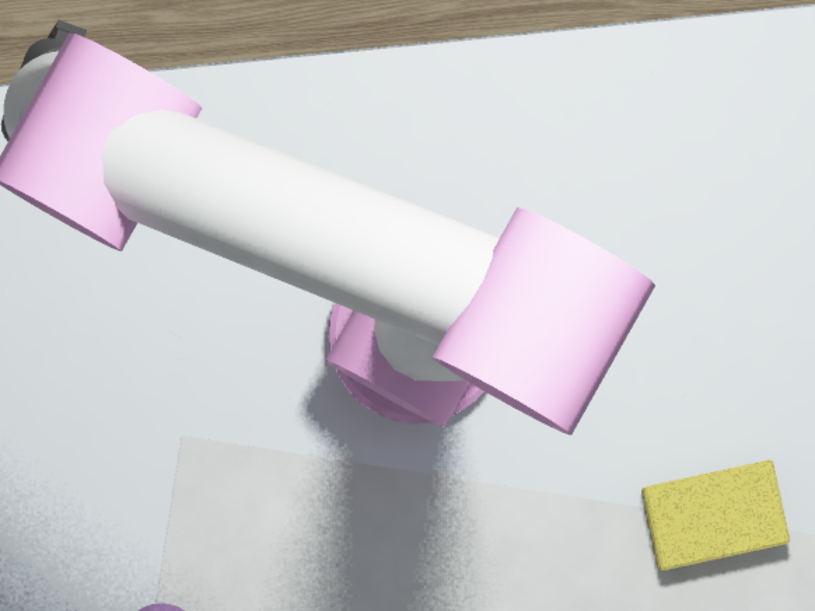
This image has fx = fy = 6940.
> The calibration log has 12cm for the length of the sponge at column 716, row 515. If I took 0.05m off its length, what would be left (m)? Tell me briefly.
It works out to 0.07m.
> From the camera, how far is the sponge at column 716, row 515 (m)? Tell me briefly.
Measured from the camera, the sponge at column 716, row 515 is 6.26m away.
